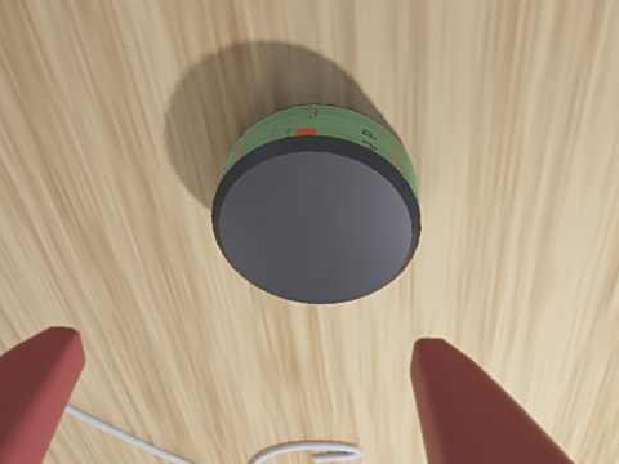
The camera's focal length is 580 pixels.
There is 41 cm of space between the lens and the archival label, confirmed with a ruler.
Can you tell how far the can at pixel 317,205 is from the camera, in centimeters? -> It's roughly 22.1 cm from the lens.
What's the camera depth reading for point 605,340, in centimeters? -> Its depth is about 30.3 cm.
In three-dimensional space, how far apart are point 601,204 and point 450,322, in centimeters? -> ~9.4 cm
